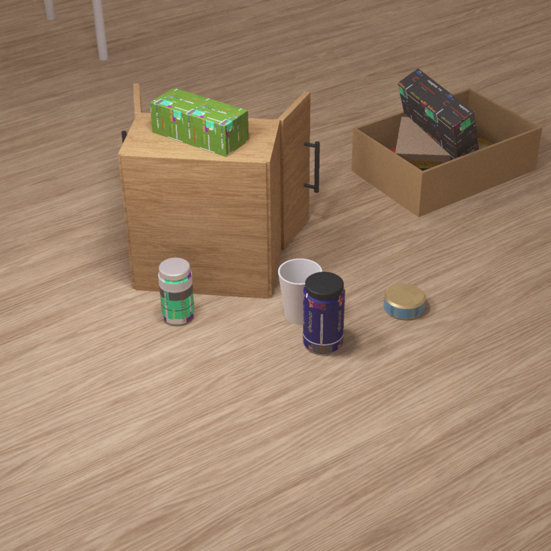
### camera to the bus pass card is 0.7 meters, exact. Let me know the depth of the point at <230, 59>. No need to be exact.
~3.2 meters

